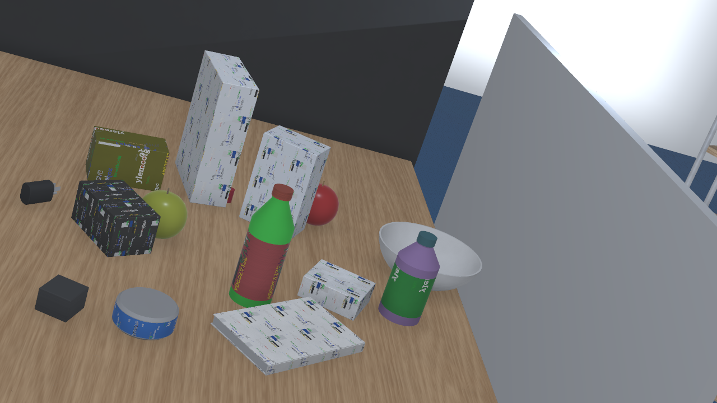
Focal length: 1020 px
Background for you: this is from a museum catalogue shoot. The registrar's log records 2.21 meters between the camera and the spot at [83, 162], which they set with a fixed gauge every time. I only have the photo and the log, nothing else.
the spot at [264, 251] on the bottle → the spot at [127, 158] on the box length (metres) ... 0.49
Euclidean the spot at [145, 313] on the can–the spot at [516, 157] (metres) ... 1.13
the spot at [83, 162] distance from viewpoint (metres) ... 2.21
